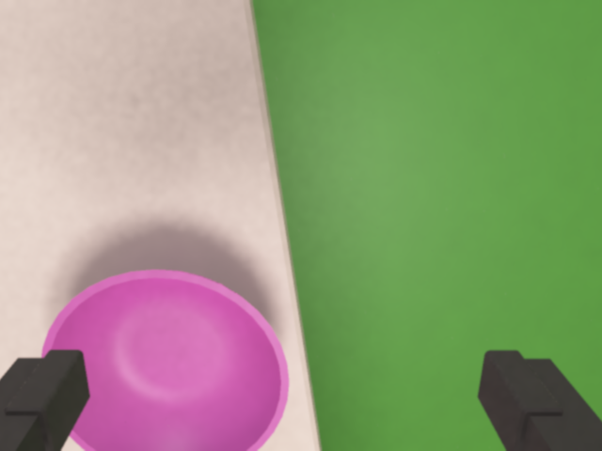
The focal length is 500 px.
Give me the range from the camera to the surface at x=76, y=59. 17.1 centimeters.
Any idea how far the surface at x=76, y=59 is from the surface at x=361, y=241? 74.1 centimeters.
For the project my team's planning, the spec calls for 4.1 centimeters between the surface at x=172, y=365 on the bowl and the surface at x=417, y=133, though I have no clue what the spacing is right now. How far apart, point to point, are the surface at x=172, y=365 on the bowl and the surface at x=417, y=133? 69.8 centimeters.
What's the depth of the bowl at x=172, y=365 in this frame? 20.7 centimeters.
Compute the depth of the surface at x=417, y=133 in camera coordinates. 82.7 centimeters.
